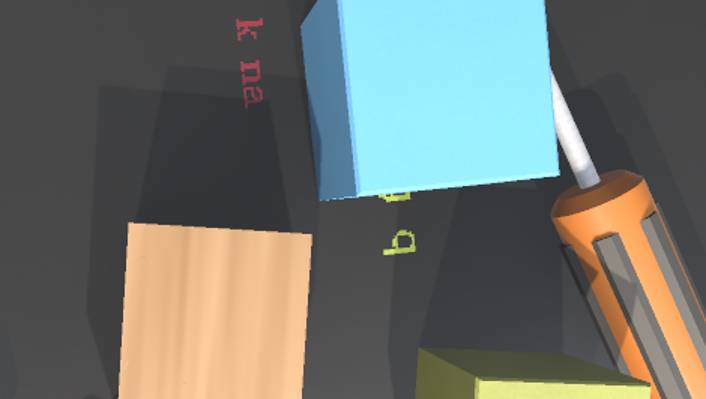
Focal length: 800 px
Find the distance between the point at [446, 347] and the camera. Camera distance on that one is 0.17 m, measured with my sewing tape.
0.17 m.
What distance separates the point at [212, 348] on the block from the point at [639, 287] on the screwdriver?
0.084 m.
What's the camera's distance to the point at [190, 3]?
0.16 m.
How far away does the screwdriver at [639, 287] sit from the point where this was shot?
0.158 m.
